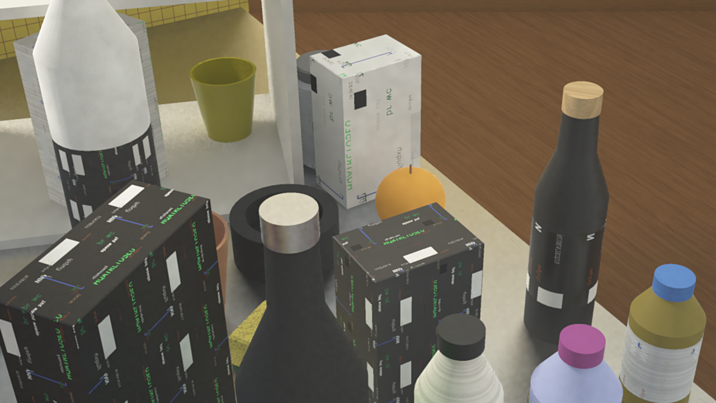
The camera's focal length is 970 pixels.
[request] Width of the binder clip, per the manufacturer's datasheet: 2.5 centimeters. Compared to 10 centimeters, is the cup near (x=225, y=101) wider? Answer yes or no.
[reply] No
